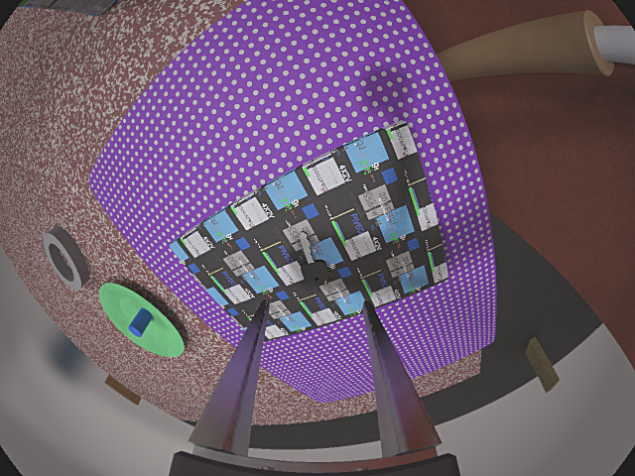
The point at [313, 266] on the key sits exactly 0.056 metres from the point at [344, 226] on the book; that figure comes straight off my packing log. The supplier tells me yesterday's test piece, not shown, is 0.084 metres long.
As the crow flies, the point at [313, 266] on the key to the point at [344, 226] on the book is 0.056 metres.
